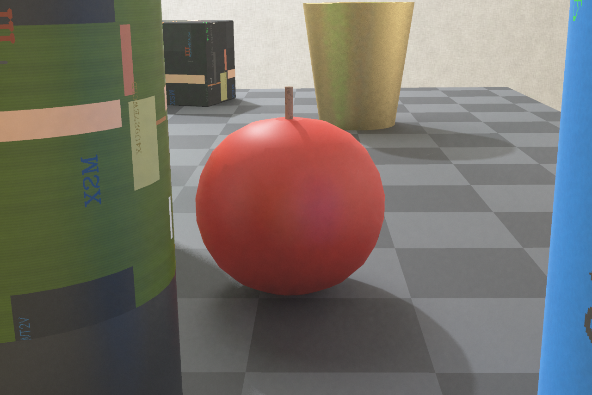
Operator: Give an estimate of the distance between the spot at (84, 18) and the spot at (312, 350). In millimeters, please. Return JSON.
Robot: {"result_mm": 119}
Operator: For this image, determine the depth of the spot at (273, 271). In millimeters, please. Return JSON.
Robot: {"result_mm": 220}
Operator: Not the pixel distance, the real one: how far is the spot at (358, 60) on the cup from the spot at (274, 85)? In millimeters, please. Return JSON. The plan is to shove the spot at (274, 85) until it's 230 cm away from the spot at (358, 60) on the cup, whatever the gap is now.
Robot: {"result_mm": 2523}
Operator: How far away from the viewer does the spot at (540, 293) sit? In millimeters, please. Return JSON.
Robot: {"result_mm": 242}
